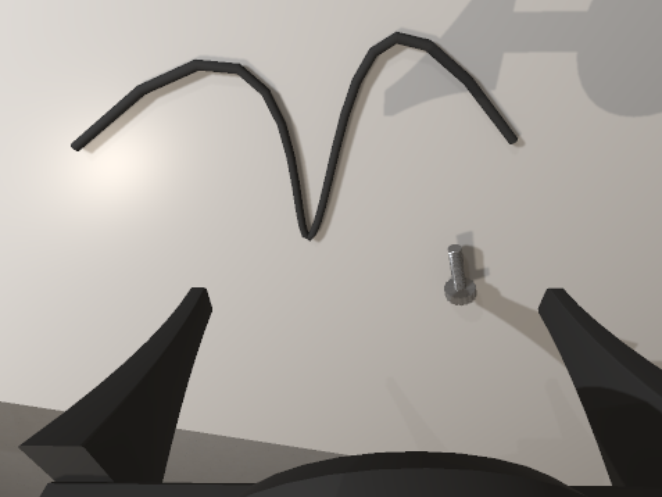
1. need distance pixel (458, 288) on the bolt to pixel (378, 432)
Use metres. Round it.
0.21
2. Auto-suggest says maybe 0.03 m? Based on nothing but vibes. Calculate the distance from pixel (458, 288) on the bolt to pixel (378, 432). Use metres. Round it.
0.21
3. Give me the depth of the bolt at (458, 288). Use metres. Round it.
0.22
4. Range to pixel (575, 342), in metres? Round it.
0.1
